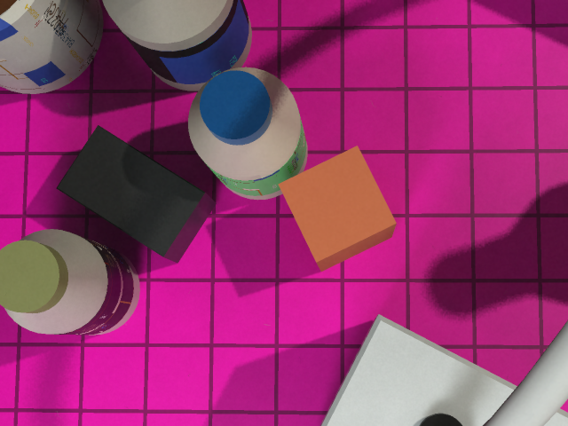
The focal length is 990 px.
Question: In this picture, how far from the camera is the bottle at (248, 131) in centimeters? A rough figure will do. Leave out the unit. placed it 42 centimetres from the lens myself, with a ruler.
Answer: 42

